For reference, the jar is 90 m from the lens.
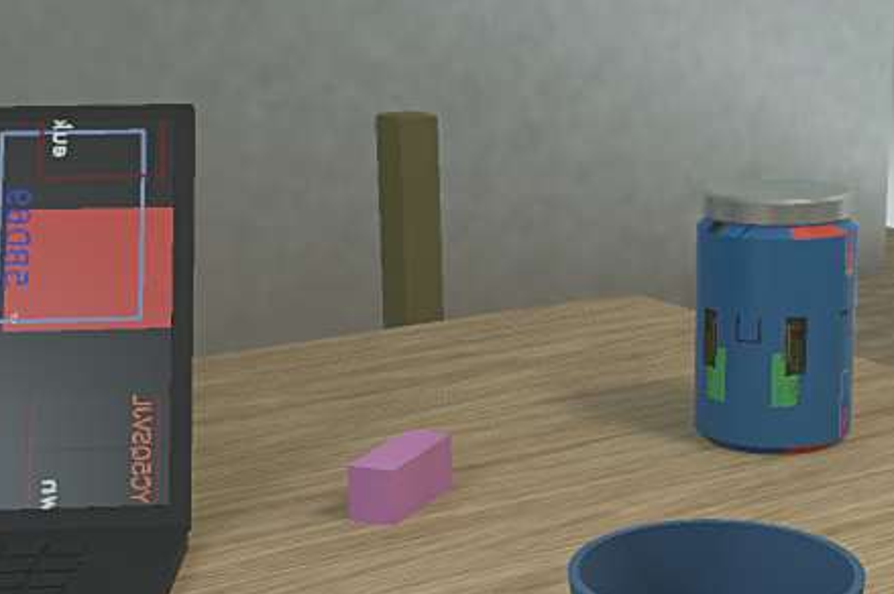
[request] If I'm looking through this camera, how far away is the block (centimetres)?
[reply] 82.2 centimetres
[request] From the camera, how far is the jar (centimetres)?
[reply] That 90 m doesn't fit this picture. I'd estimate 90 centimetres.
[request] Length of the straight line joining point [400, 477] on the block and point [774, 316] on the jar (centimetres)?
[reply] 22.1 centimetres
